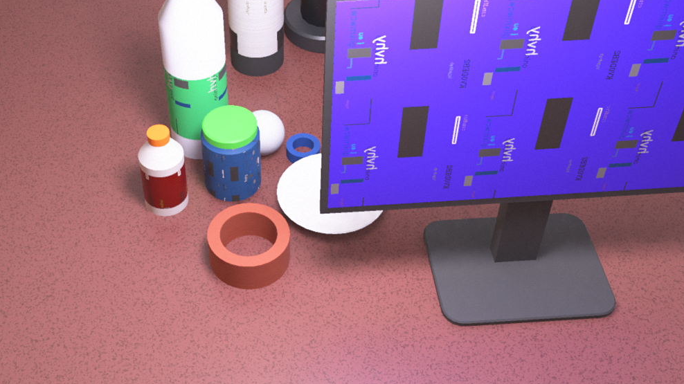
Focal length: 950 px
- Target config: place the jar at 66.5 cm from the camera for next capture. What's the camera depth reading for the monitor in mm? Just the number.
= 1061
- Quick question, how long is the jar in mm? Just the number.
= 135
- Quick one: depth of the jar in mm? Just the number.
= 1282
